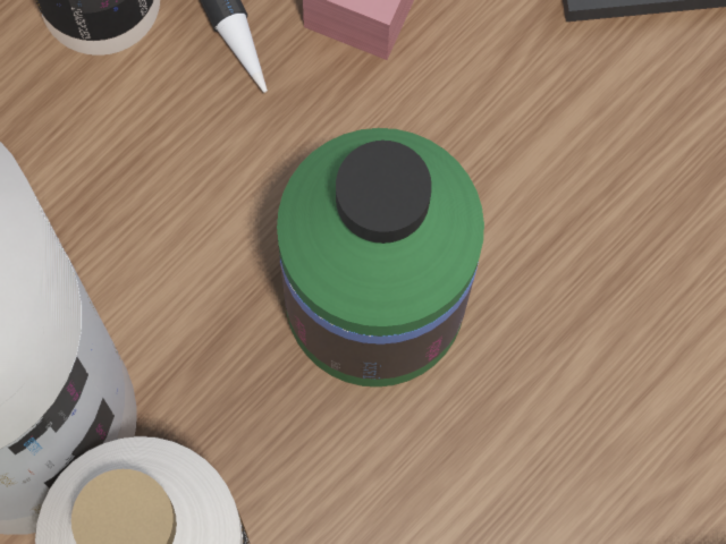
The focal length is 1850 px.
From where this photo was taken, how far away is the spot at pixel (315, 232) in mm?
601 mm.
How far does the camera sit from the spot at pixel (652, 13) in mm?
745 mm.
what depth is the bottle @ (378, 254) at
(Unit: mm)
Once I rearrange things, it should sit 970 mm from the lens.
591 mm.
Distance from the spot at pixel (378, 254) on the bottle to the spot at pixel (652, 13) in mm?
215 mm.
